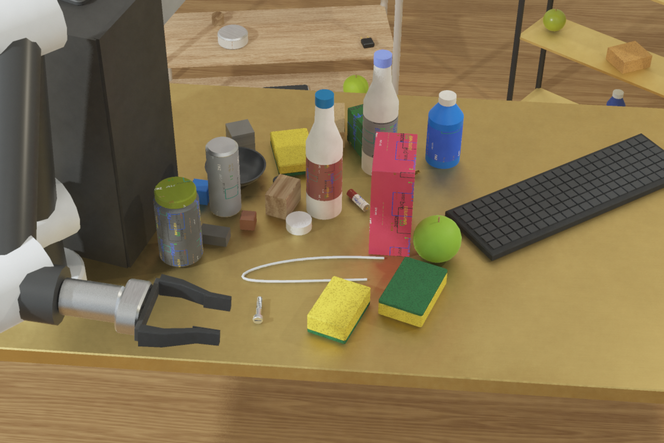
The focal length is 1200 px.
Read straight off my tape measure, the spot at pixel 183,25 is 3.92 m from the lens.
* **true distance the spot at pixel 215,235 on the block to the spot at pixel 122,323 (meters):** 0.64
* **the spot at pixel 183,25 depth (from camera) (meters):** 3.92
